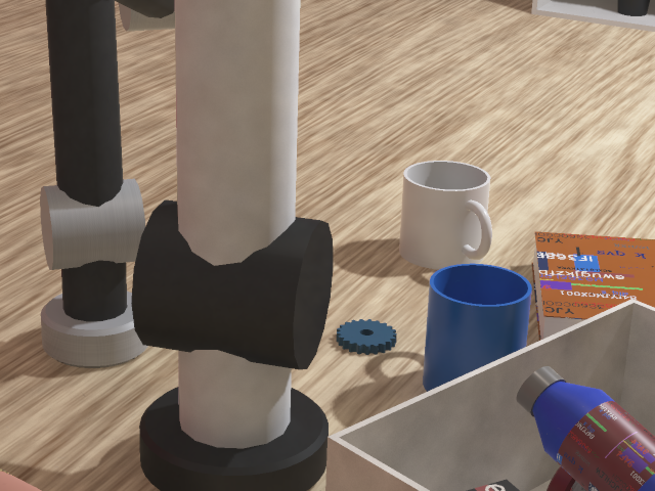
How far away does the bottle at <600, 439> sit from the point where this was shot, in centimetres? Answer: 82.2 cm
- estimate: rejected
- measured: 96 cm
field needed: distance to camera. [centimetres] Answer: 96 cm
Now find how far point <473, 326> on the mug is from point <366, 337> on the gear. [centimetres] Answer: 16.5 cm
